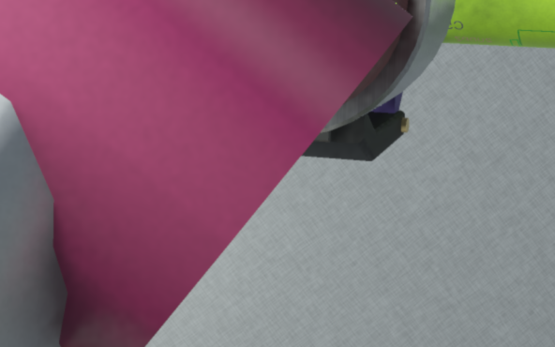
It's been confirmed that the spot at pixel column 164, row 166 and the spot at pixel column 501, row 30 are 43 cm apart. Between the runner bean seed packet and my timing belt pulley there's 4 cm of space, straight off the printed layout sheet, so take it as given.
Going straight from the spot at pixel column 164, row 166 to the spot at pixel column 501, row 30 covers 43 cm.
